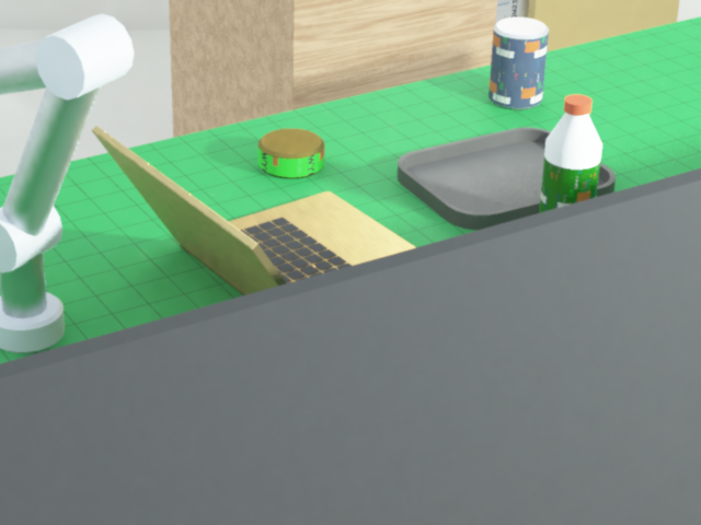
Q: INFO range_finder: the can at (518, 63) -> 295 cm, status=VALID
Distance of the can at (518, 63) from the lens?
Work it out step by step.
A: Distance from the camera ~ 295.0 cm (given)
There's nothing to calculate: the depth is 295.0 cm.
